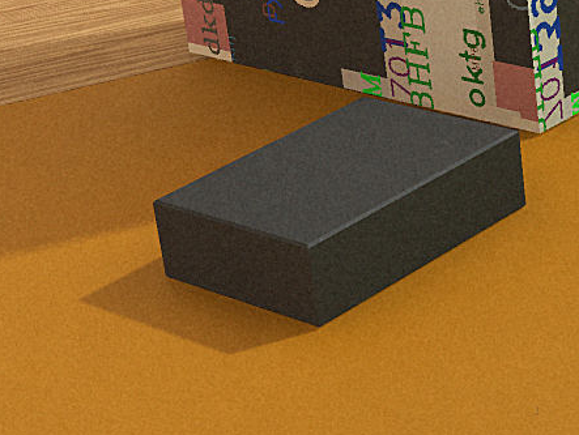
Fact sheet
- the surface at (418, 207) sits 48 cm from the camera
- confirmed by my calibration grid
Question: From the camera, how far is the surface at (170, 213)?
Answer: The surface at (170, 213) is at a depth of 48.8 cm.

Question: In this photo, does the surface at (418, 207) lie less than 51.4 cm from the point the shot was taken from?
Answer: Yes

